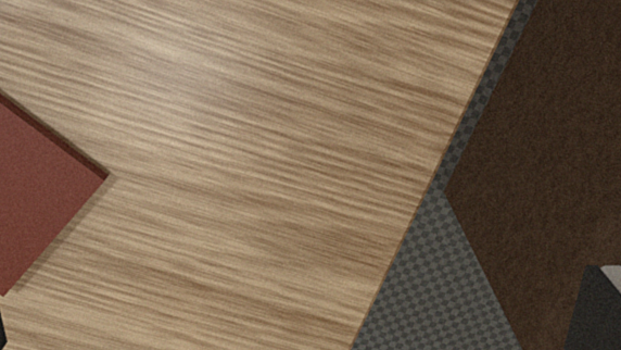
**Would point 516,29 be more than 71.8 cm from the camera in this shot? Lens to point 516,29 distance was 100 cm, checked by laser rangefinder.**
yes

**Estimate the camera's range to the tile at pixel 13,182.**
24.2 cm

